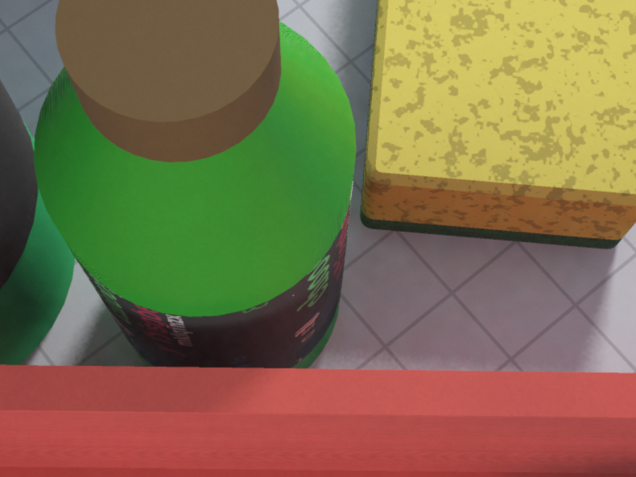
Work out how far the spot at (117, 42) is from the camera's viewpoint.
14.4 centimetres.
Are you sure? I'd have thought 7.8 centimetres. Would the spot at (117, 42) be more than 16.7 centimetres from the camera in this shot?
No.
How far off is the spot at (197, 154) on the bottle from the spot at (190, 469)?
11.7 centimetres.
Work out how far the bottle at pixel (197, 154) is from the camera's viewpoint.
15.1 centimetres.
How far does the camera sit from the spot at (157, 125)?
14.1 centimetres.
